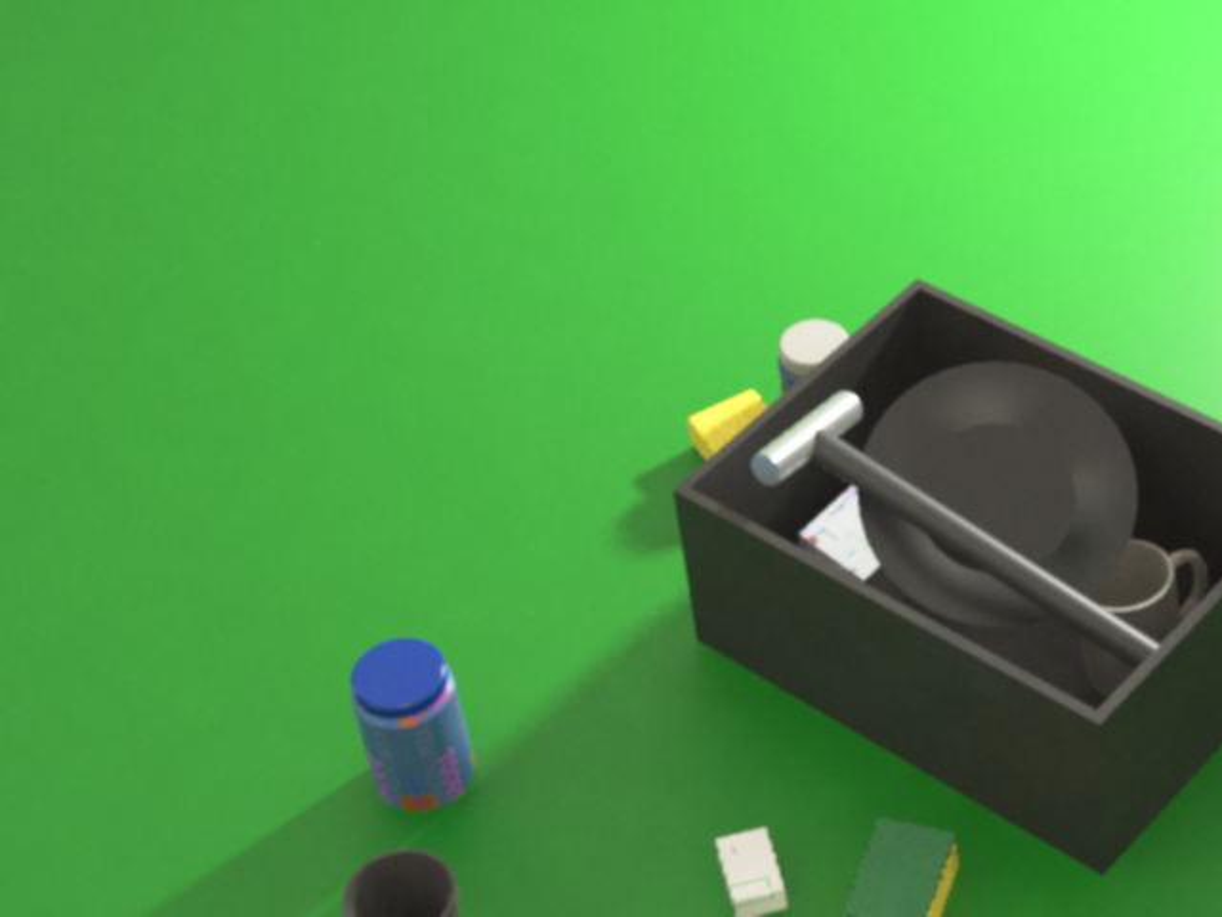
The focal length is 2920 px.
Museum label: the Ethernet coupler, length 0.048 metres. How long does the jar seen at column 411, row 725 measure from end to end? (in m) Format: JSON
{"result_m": 0.13}
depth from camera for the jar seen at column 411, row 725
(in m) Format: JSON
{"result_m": 2.17}
